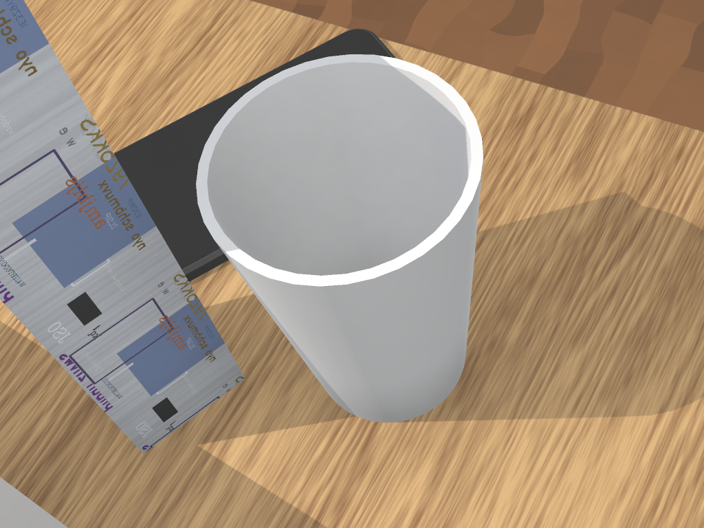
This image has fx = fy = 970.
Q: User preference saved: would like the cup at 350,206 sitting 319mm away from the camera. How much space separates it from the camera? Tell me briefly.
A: The depth is 315mm.
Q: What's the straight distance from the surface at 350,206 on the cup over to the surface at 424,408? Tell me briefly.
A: Just about 71mm.
